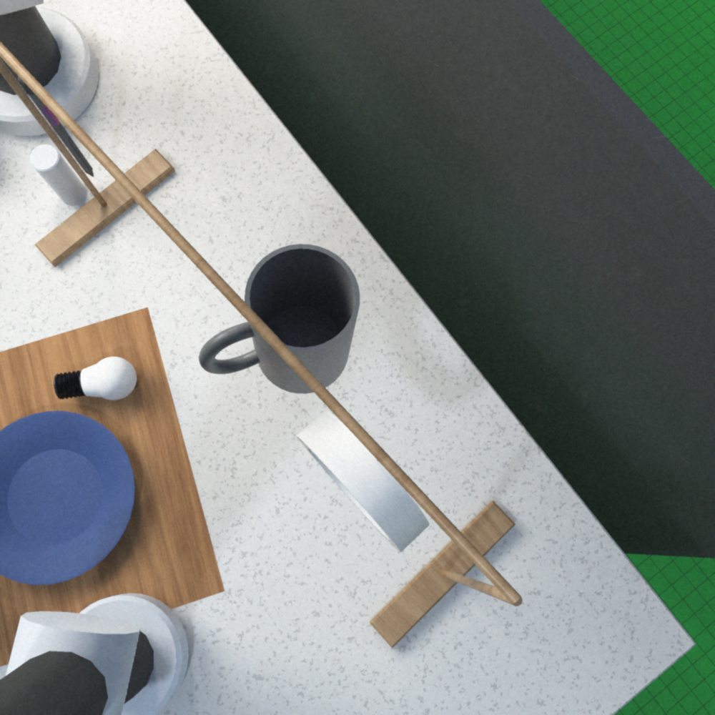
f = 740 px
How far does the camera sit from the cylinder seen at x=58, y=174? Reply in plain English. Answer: The distance from the camera to the cylinder seen at x=58, y=174 is 28.3 in.
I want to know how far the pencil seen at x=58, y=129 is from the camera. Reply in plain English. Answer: The z-distance from the camera to the pencil seen at x=58, y=129 is 20.5 in.
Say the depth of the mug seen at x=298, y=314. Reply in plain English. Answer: Relative to the camera, the mug seen at x=298, y=314 sits at a depth of 21.3 in.
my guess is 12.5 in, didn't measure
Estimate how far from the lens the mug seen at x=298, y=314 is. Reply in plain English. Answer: The distance from the camera to the mug seen at x=298, y=314 is 21.3 in.
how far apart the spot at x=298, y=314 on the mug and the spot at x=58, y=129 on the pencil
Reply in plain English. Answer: The 3D distance between the spot at x=298, y=314 on the mug and the spot at x=58, y=129 on the pencil comes to 8.3 in.
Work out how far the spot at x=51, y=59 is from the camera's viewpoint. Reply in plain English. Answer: The distance between the lens and the spot at x=51, y=59 is 29.9 in.
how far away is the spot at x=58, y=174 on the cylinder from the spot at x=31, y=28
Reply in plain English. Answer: The vector from the spot at x=58, y=174 on the cylinder to the spot at x=31, y=28 has a length of 5.6 in.
